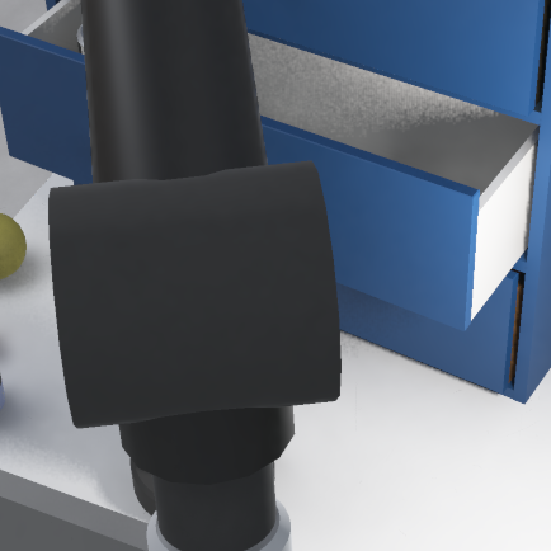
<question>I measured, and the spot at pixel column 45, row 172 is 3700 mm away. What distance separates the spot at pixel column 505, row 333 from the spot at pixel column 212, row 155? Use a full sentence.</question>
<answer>The Euclidean distance from the spot at pixel column 505, row 333 to the spot at pixel column 212, row 155 measures 1116 mm.</answer>
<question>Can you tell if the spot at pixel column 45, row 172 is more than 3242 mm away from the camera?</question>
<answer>yes</answer>
